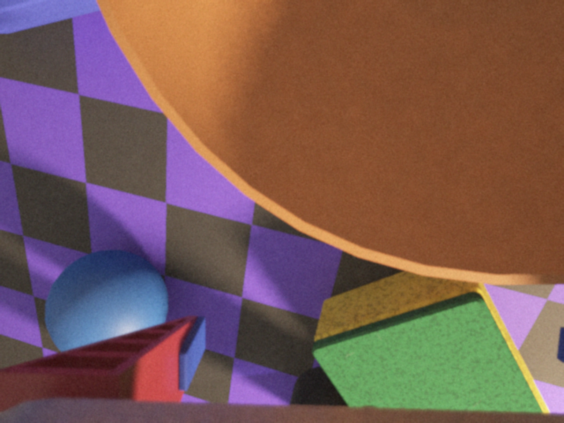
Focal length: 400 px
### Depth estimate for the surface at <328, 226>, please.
10.9 cm

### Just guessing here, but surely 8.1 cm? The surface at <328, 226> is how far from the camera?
10.9 cm

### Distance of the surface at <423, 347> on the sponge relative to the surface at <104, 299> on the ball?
13.7 cm

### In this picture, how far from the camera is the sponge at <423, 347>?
15.9 cm

